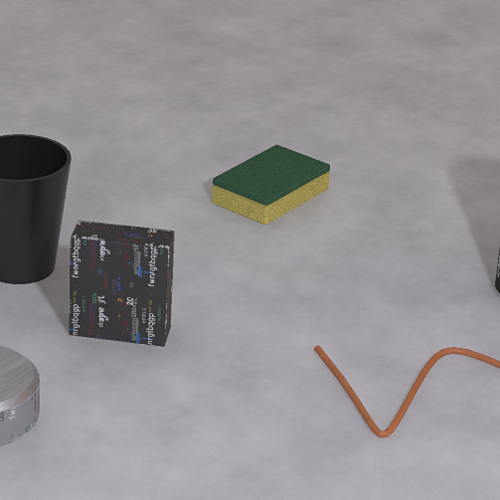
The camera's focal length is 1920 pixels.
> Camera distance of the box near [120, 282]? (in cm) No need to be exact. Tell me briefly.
The depth is 138 centimetres.
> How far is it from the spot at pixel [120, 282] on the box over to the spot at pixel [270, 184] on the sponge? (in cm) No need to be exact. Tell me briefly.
Straight line: 24 centimetres.
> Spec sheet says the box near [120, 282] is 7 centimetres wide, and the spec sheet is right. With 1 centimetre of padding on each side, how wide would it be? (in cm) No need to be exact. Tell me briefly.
It works out to 9 centimetres.
